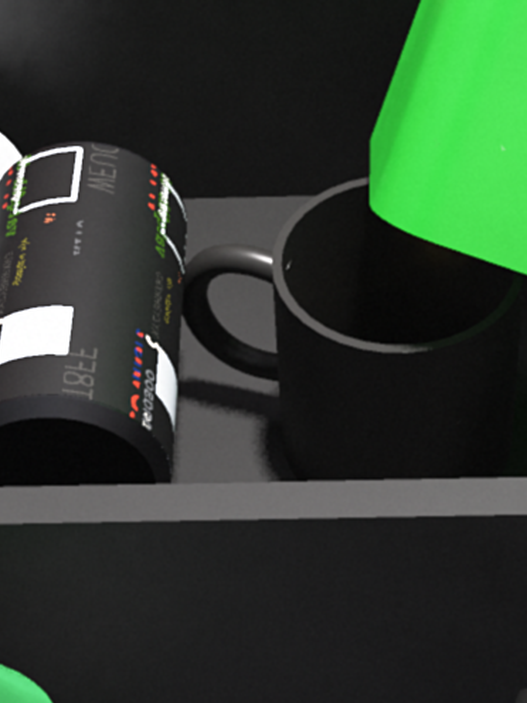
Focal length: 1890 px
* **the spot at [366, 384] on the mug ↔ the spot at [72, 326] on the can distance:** 9.3 centimeters
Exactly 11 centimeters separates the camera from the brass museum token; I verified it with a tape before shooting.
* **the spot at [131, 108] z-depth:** 70.3 centimeters
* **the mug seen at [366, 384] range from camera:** 57.6 centimeters
